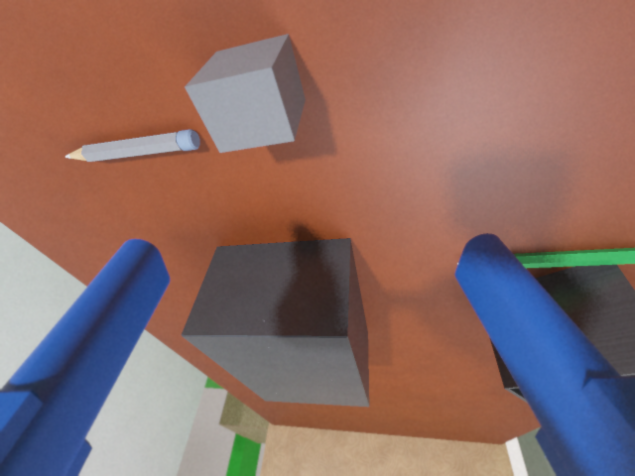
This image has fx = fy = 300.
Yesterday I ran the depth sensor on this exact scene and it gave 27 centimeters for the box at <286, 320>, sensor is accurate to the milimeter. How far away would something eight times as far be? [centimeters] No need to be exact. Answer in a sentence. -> It works out to 216 centimeters.
